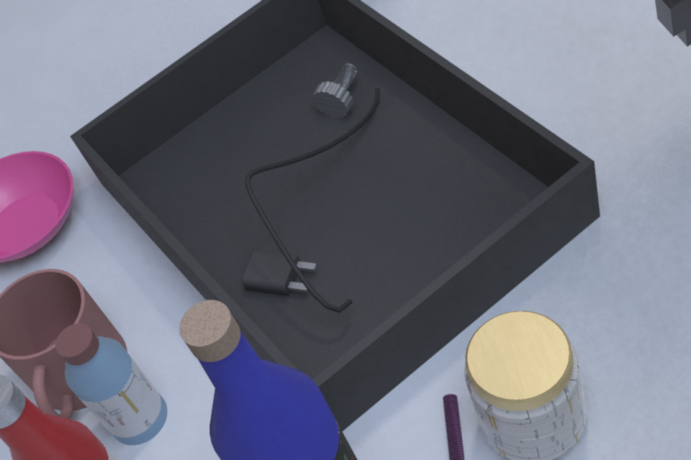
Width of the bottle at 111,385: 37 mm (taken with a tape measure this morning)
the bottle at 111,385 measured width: 37 mm.
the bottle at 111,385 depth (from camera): 635 mm.
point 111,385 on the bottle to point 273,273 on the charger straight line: 136 mm.
